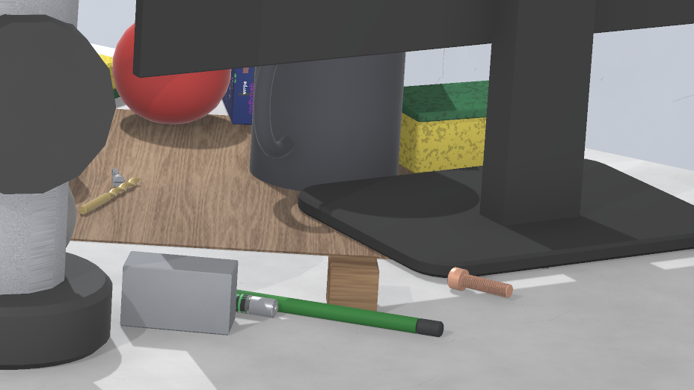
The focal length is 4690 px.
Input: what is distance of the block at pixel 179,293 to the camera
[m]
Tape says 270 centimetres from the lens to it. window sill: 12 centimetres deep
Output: 2.7 metres
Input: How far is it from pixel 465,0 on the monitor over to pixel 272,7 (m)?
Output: 0.14 metres
